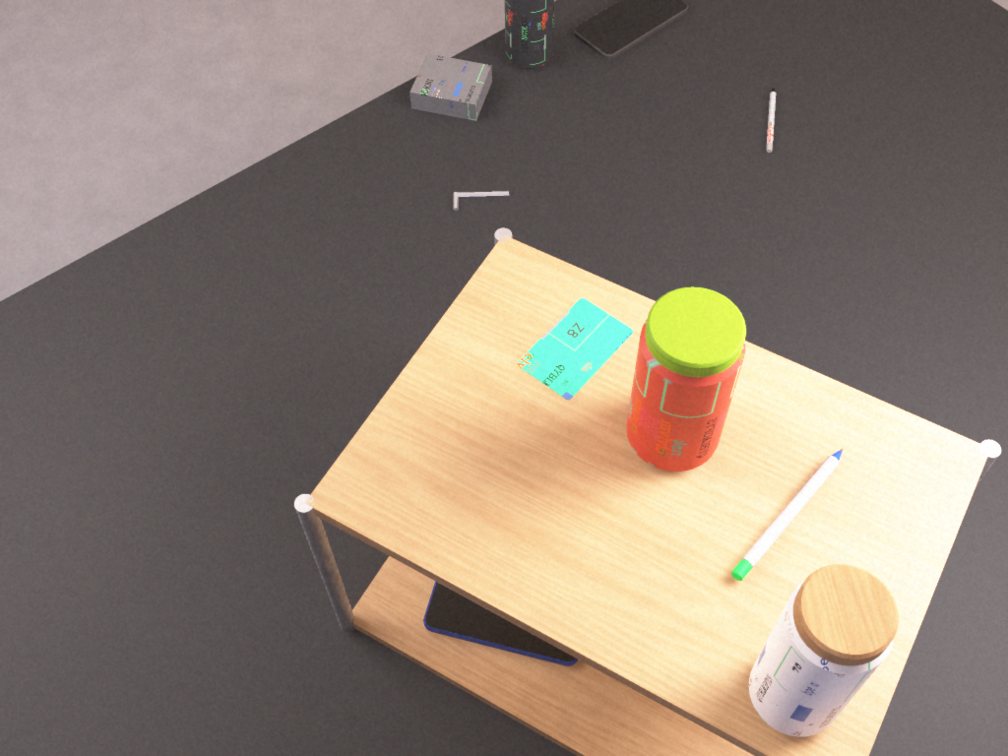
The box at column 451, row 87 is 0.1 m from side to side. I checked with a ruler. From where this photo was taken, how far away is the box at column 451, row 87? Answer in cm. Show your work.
Actual span = 10.0 cm (from the question)
Edge pixels: (416, 80), (486, 93)
Apparent span = sqrt((486 - 416)^2 + (93 - 80)^2) = 71 px
Focal length ≈ 1140 px
Depth = focal length * actual span / apparent span = 1140 * 10.0 / 71 = 160.6 cm
